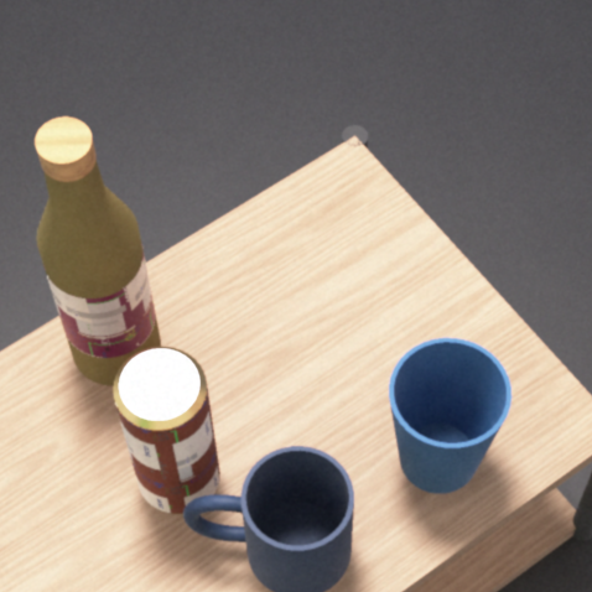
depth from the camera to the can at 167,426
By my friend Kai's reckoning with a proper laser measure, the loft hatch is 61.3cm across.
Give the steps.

Real size ≈ 5.0 cm
Edges: (125, 436), (212, 423)
Apparent size = √((212 − 125)² + (436 − 423)²) = 88 px
Focal length ≈ 1500 px
Depth = focal length × real size / apparent size = 1500 × 5.0 / 88 = 85.2 cm
